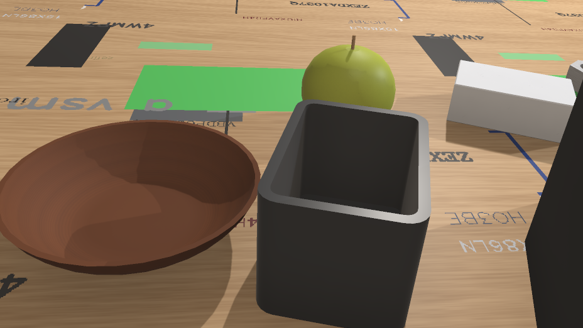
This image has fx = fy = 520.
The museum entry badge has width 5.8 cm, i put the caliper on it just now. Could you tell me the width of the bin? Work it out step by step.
Distance ≈ 21.1 cm
Edges: (257, 198), (426, 229)
Span in pixels = sqrt((426 - 257)^2 + (229 - 198)^2) = 172 px
Real span = distance * span in pixels / focal length = 21.1 * 172 / 520 = 7.0 cm
